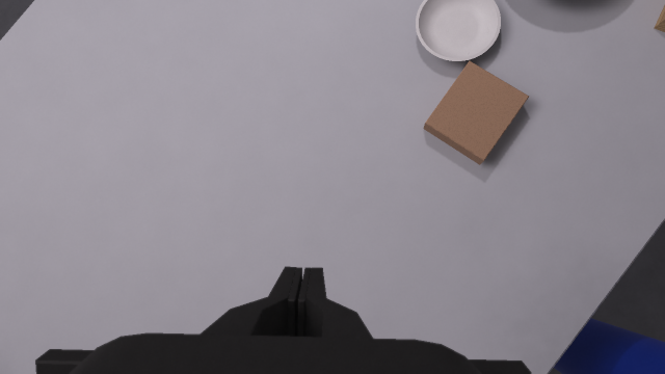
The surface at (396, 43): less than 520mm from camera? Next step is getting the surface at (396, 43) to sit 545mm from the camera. yes
